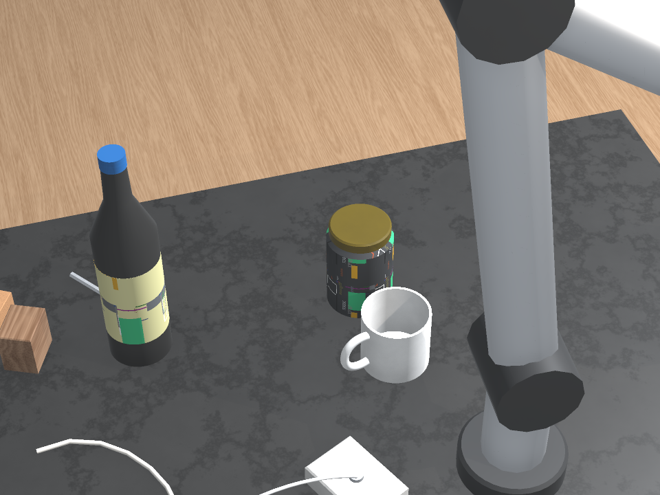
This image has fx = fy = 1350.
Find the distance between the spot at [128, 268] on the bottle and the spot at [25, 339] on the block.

0.6ft

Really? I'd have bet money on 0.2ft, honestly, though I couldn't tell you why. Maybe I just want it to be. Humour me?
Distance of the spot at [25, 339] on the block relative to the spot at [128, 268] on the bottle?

0.6ft

